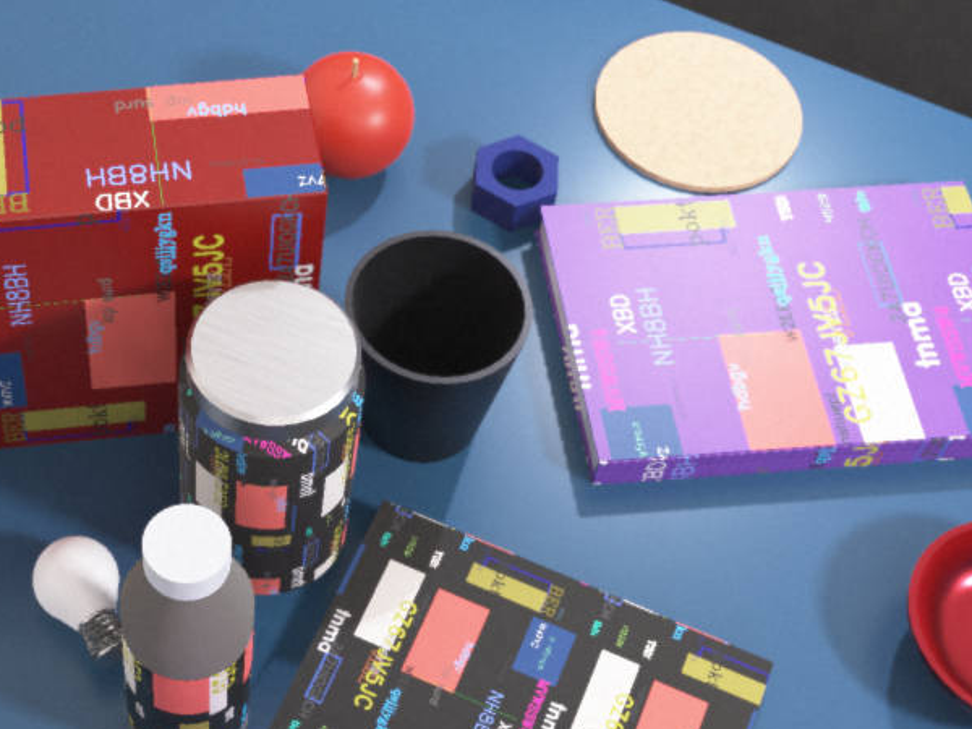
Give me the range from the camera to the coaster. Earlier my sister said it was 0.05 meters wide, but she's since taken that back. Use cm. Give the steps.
Actual span ≈ 10.1 cm
Edge pixels: (599, 79), (796, 144)
Apparent span = √((796 − 599)² + (144 − 79)²) = 207 px
Focal length ≈ 1890 px
Depth = focal length × actual span ÷ apparent span = 1890 × 10.1 ÷ 207 = 92.2 cm
